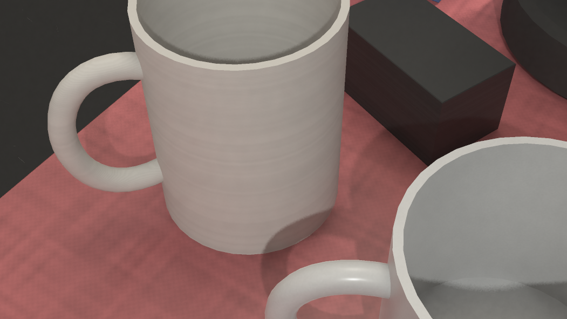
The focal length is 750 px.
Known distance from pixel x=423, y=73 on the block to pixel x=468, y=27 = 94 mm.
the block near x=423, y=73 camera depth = 294 mm.
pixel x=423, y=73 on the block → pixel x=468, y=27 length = 94 mm.
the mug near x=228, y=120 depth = 230 mm.
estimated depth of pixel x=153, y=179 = 278 mm.
